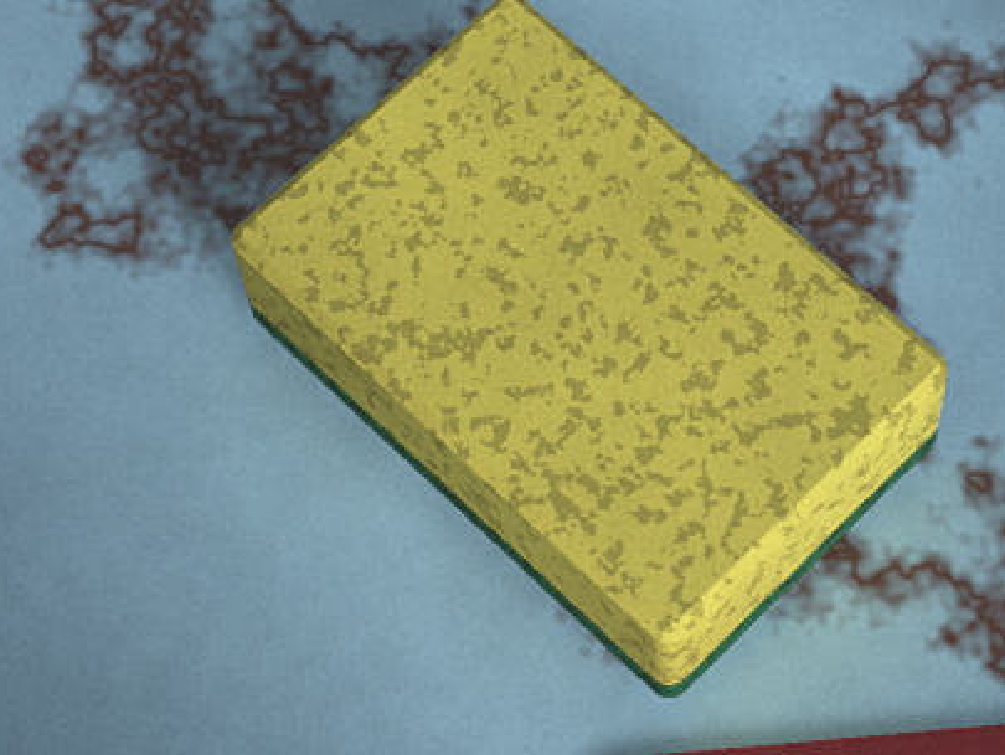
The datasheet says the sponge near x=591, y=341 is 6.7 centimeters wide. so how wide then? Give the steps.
Real span ≈ 6.7 cm (from the question)
No estimate is needed, so the answer is 6.7 cm.
